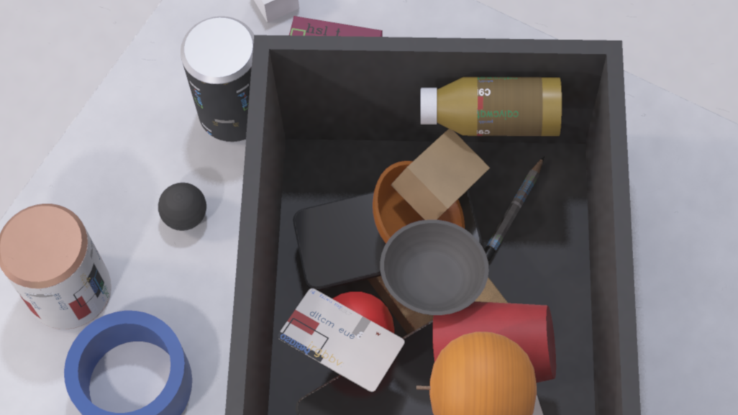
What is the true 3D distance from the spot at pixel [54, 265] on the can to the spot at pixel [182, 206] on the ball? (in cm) around 13.8 cm
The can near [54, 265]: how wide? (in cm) around 7.1 cm
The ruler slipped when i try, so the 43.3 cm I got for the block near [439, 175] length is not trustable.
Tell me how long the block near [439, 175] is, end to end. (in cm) around 6.9 cm
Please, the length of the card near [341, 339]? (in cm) around 8.5 cm
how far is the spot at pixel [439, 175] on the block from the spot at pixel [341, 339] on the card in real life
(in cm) around 15.9 cm
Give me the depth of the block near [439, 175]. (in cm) around 119.5 cm
